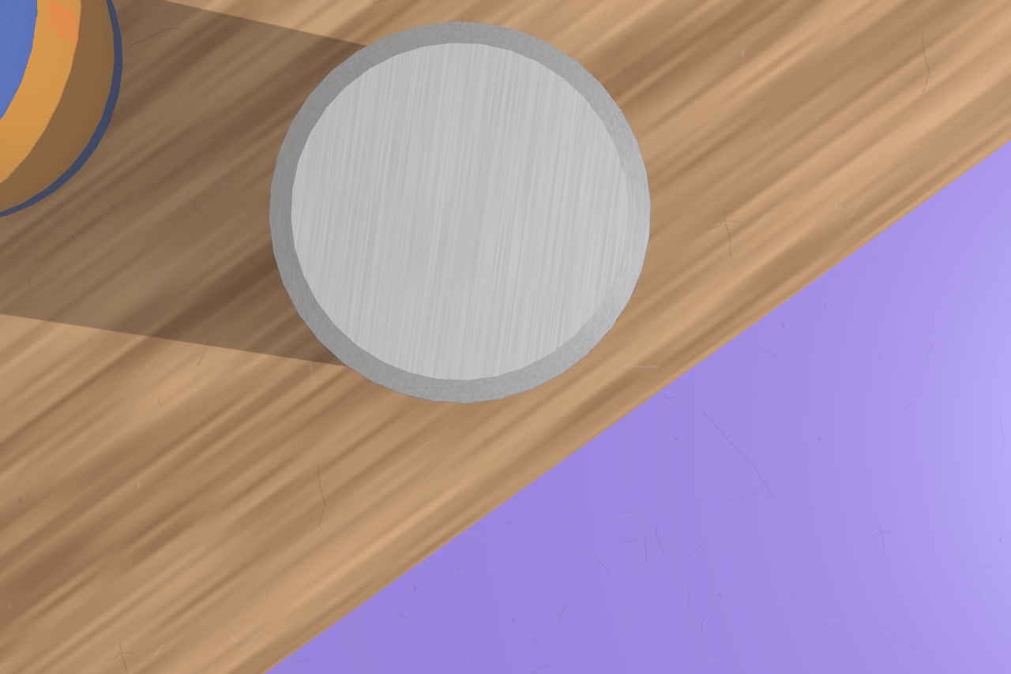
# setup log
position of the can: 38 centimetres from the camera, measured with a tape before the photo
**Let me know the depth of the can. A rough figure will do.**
38 centimetres

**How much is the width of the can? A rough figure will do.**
approximately 5 centimetres

